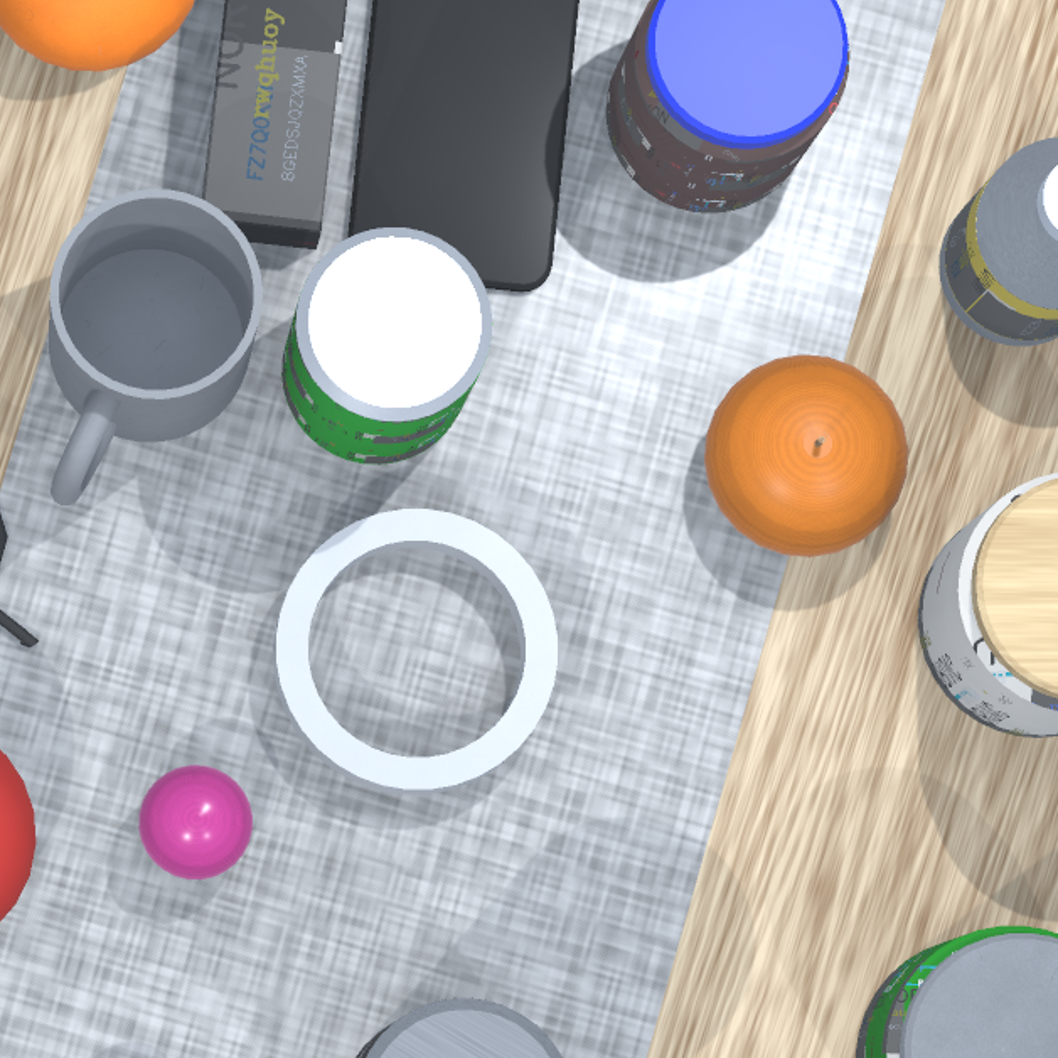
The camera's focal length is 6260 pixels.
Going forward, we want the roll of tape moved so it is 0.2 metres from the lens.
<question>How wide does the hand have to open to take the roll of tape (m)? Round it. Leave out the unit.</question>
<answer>0.1</answer>
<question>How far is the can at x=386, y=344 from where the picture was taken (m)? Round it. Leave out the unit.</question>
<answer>2.1</answer>
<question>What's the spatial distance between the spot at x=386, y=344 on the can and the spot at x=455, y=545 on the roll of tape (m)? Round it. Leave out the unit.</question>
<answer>0.1</answer>
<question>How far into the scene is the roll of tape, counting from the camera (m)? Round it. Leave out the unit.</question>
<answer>2.2</answer>
